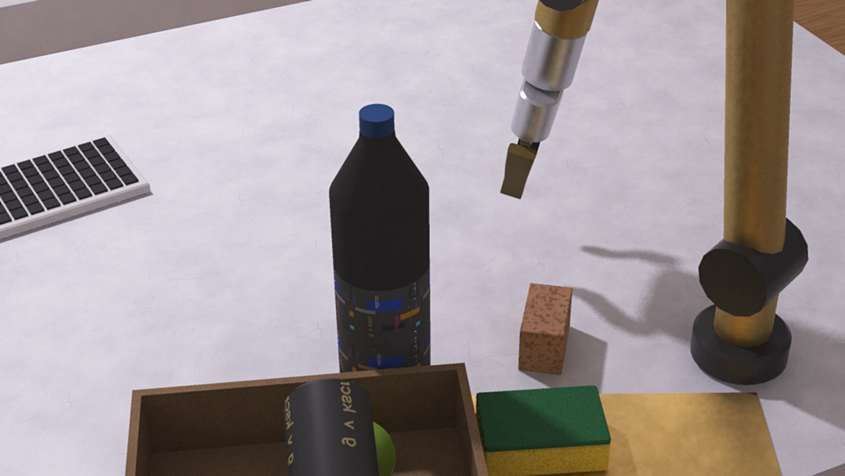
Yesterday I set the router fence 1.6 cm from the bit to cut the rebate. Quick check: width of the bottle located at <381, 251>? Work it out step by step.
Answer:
Depth ≈ 120.1 cm
Endpoints: (331, 239), (429, 234)
Apparent size = √((429 − 331)² + (239 − 234)²) = 98 px
Focal length ≈ 1370 px
Real size = depth × apparent size ÷ focal length = 120.1 × 98 ÷ 1370 = 8.6 cm
